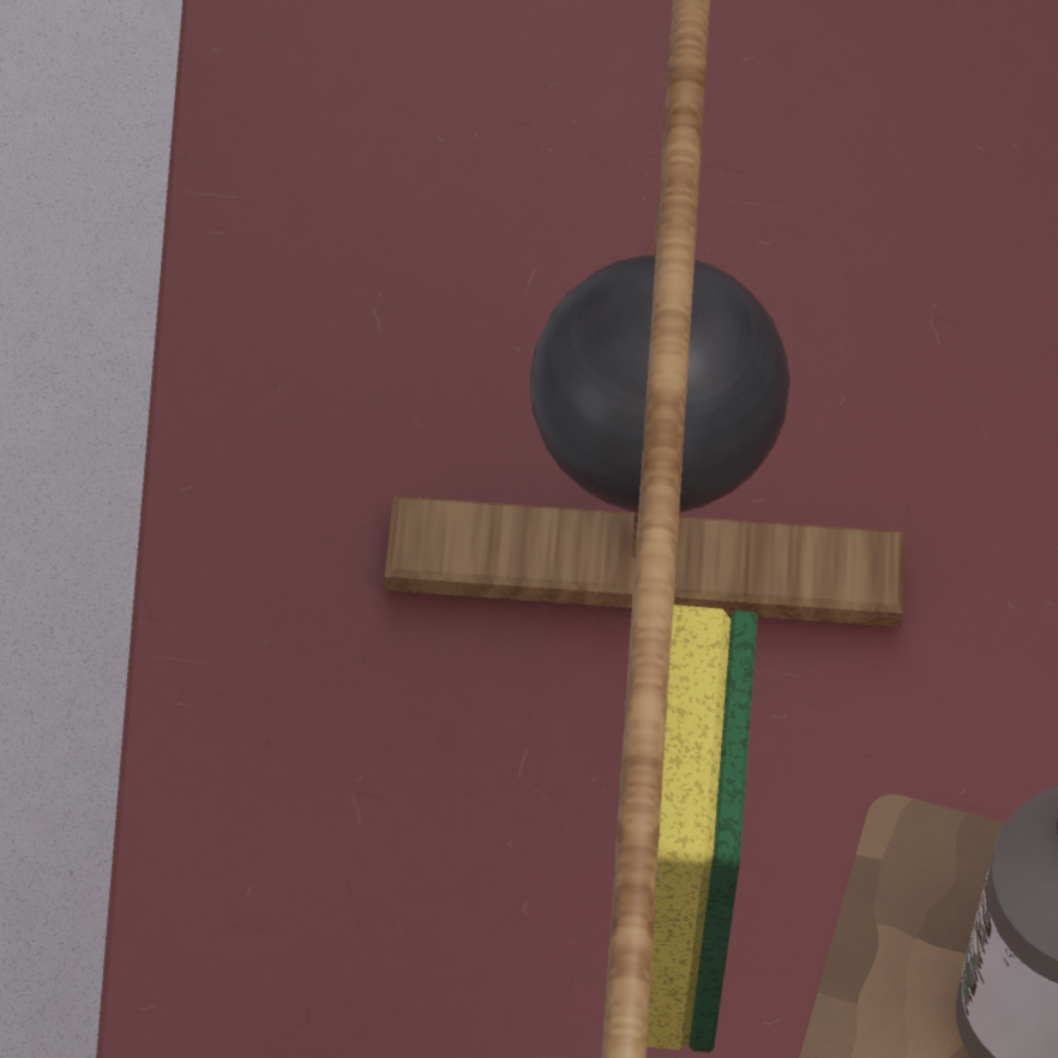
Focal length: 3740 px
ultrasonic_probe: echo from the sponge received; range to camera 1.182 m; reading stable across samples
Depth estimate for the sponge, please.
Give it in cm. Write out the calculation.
Depth = 118.2 cm (given)
No estimate is needed, so the answer is 118.2 cm.
